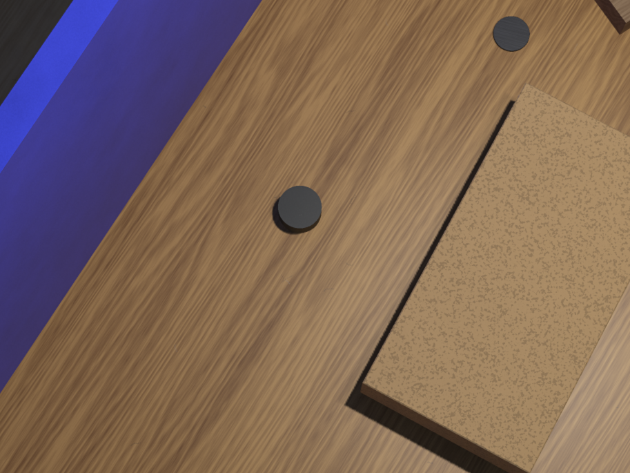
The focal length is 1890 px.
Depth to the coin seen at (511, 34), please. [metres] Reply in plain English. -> Relative to the camera, the coin seen at (511, 34) sits at a depth of 1.31 m.
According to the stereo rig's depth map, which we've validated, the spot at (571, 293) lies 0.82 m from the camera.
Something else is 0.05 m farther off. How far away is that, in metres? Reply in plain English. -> Going by the figure you gave, it's 0.87 m.
